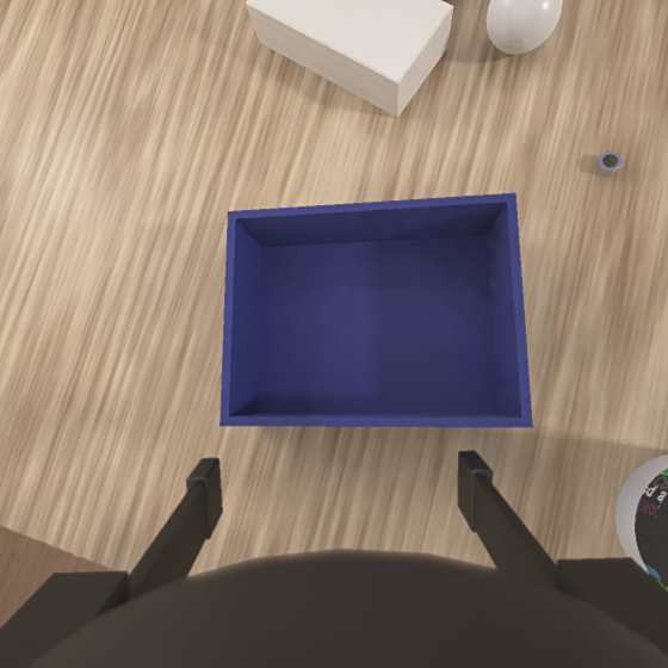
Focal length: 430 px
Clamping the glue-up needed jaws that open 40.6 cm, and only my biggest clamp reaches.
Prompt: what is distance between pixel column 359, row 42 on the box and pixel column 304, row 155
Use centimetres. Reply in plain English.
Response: Straight-line distance, pixel column 359, row 42 on the box to pixel column 304, row 155: 5.8 cm.

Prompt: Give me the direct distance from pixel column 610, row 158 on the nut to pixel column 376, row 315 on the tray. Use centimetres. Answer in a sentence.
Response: The 3D distance between pixel column 610, row 158 on the nut and pixel column 376, row 315 on the tray comes to 13.6 cm.

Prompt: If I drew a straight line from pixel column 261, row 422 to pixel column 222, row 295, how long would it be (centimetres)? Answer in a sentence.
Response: Pixel column 261, row 422 and pixel column 222, row 295 are 8.3 cm apart.

